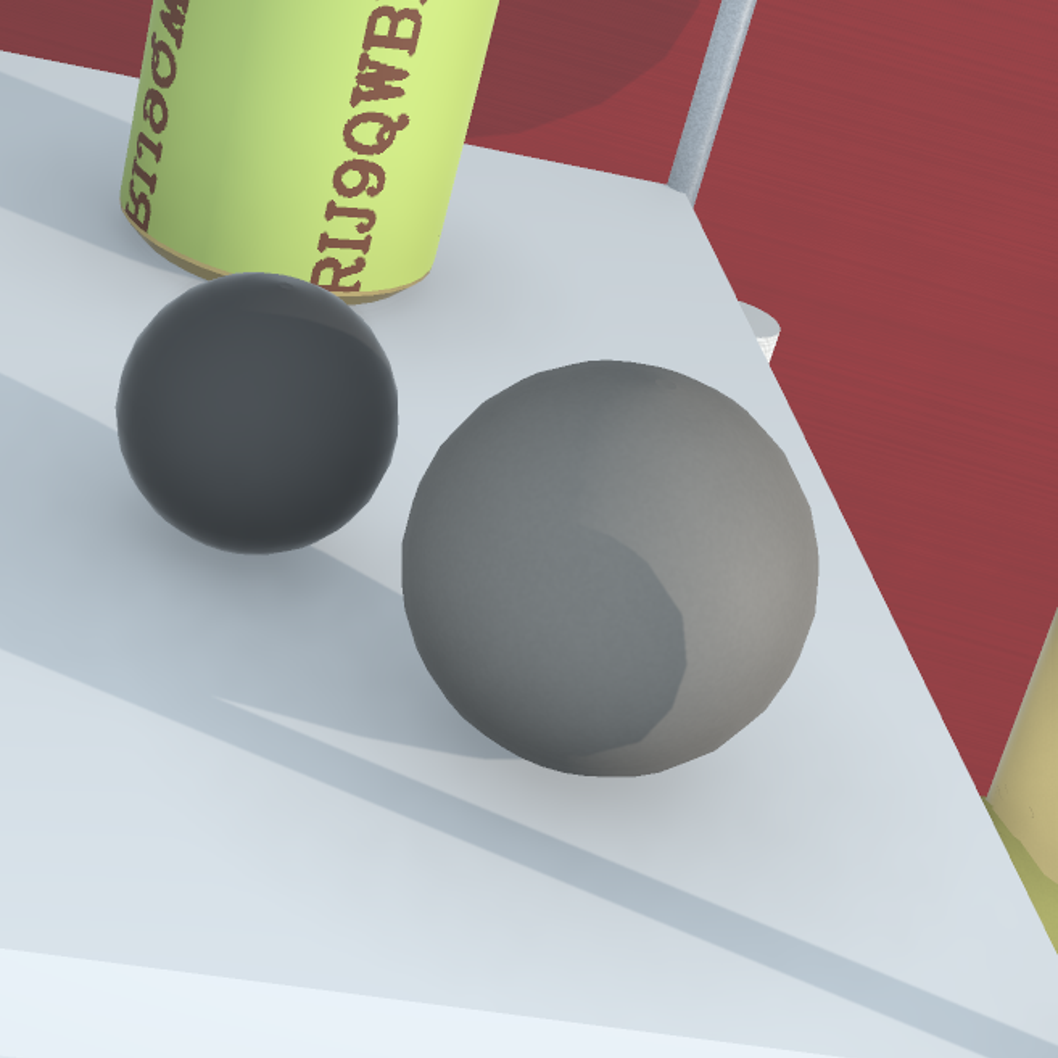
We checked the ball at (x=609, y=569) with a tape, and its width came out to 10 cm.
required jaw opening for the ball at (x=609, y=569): 10 cm
